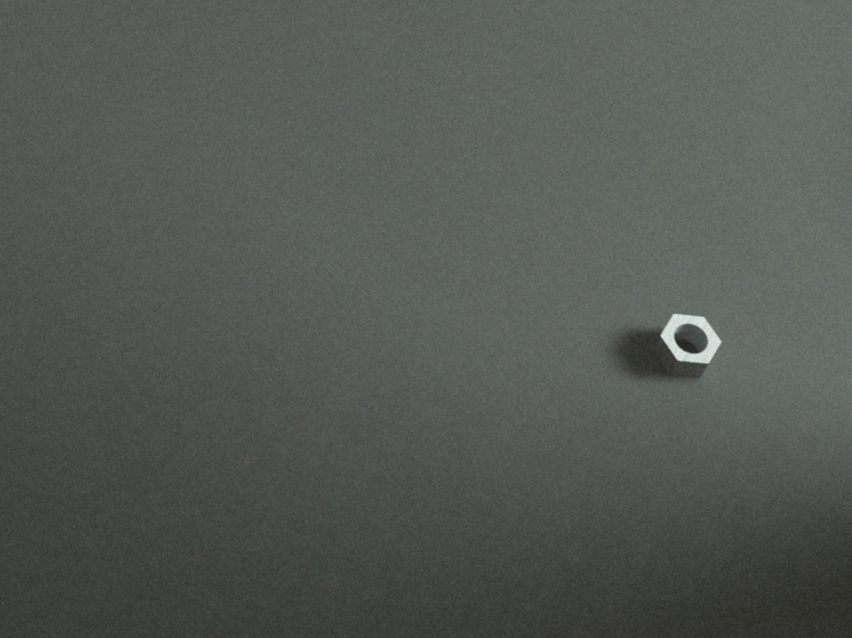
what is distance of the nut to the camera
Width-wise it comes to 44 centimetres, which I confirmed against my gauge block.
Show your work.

44 centimetres can't be right, so I'll go by the picture.
Real span ≈ 1.9 cm
Edge pixels: (663, 332), (710, 360)
Apparent span = sqrt((710 - 663)^2 + (360 - 332)^2) = 55 px
Focal length ≈ 2100 px
Distance = focal length * real span / apparent span = 2100 * 1.9 / 55 = 72.5 cm
